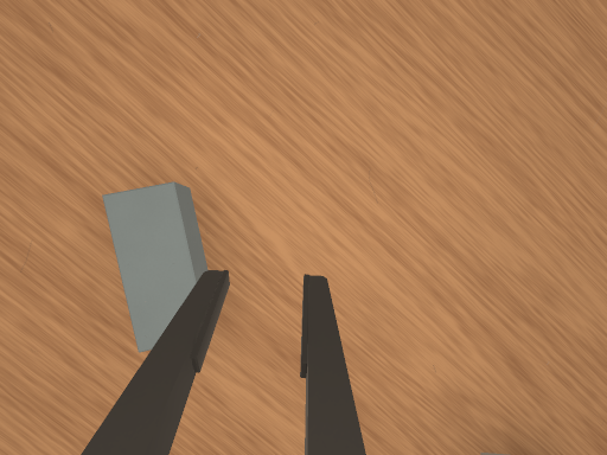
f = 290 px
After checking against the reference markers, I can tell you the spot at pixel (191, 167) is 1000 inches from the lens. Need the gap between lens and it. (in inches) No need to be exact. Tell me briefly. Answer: About 6 inches, going by the photo. Is 1000 inches a typo?
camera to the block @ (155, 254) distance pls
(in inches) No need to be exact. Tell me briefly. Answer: Close to 5 inches.
